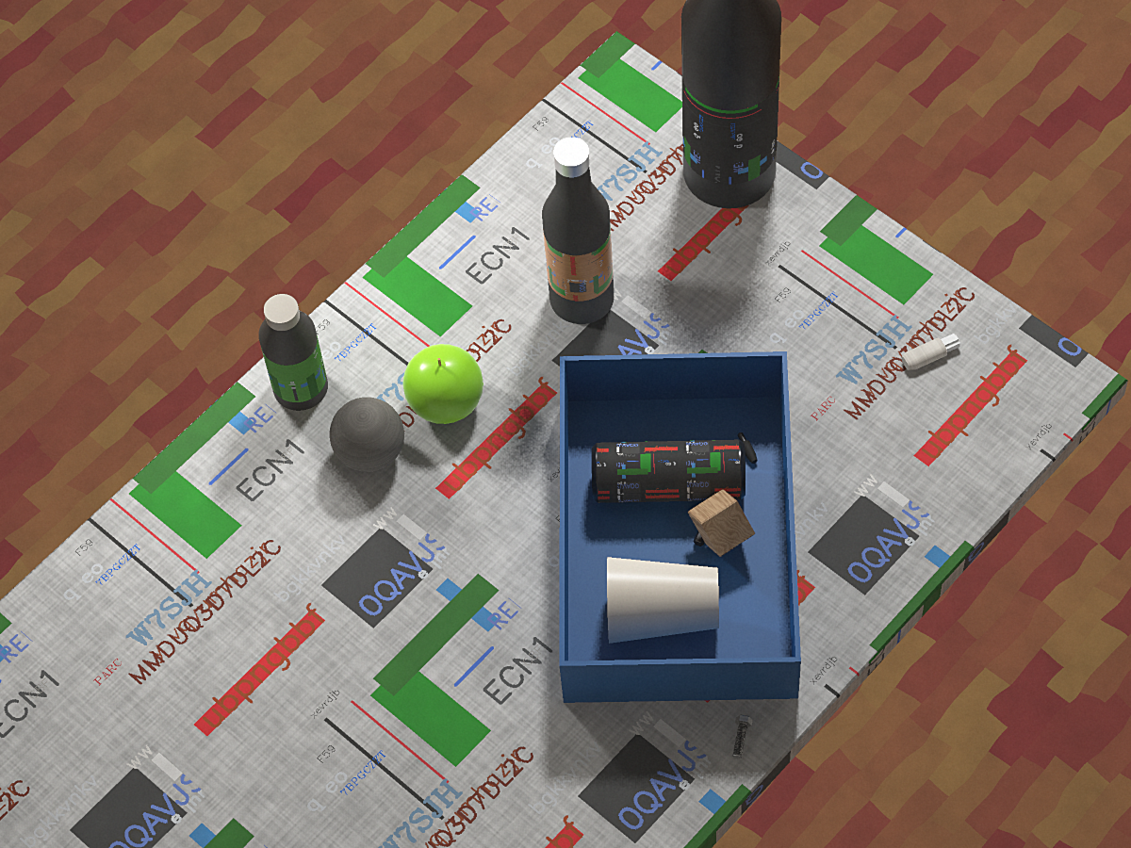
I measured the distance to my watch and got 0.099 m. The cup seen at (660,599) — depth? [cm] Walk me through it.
Physical size ≈ 9.4 cm
Edge pixels: (607, 600), (718, 600)
Size in the image = 718 - 607 = 111 px
Focal length ≈ 2750 px
Depth = focal length · physical size / size in the image = 2750 · 9.4 / 111 = 232.9 cm
